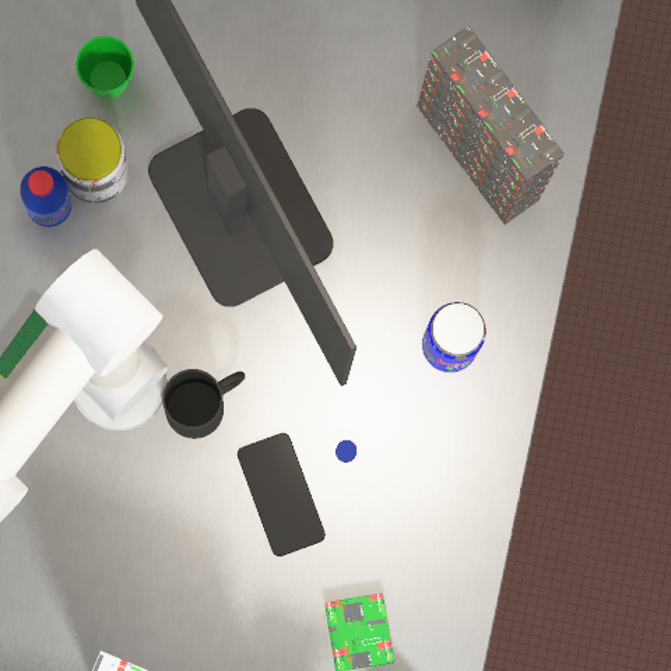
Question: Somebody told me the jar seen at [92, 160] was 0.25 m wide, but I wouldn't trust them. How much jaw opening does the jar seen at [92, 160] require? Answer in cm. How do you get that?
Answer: Distance from the camera ≈ 345.2 cm
Edges: (62, 170), (123, 149)
Size in the image = √((123 - 62)² + (170 - 149)²) = 65 px
Focal length ≈ 2830 px
Actual size = distance from the camera × size in the image / focal length = 345.2 × 65 / 2830 = 7.9 cm
